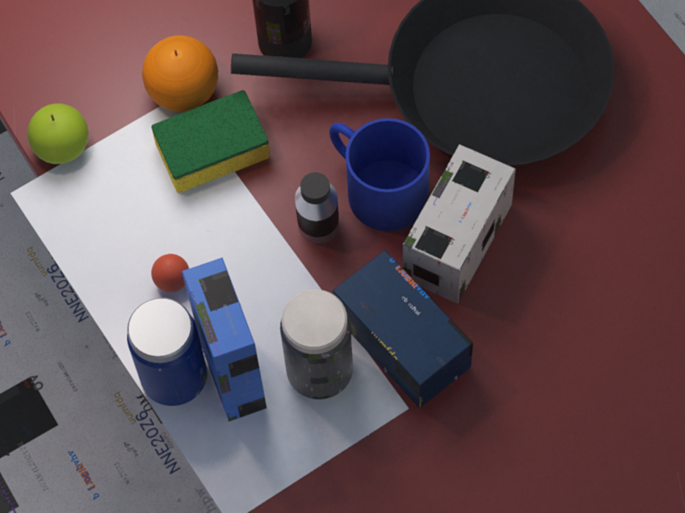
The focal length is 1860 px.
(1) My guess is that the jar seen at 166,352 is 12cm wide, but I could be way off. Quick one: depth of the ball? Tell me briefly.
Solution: That's 189cm.
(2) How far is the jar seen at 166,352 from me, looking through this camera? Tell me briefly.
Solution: The depth is 176cm.
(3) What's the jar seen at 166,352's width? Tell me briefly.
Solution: I'd say 7cm.
